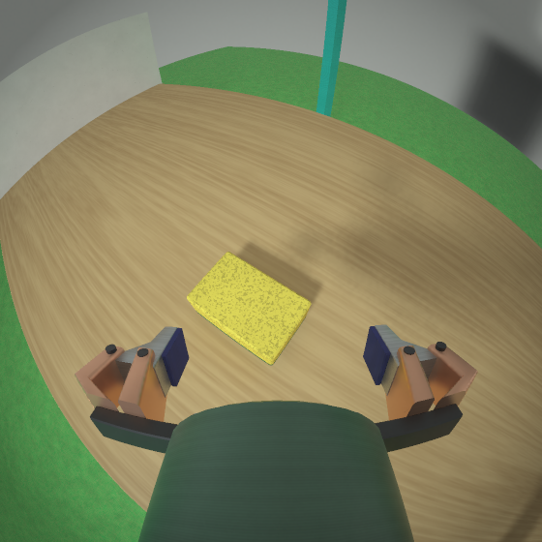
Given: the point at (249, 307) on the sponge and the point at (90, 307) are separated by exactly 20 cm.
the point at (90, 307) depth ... 24 cm.
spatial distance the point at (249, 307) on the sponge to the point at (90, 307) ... 20 cm.
